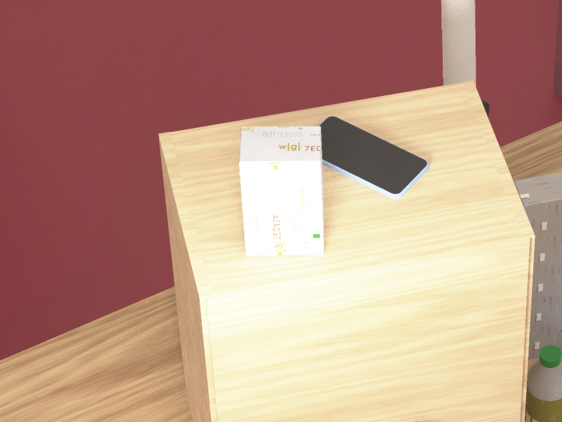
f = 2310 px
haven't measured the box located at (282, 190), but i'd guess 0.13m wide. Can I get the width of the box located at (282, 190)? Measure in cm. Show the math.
Depth ≈ 273.8 cm
Edges: (241, 191), (322, 189)
Apparent span = √((322 - 241)² + (191 - 189)²) = 81 px
Real span = depth · apparent span / focal length = 273.8 · 81 / 2310 = 9.6 cm
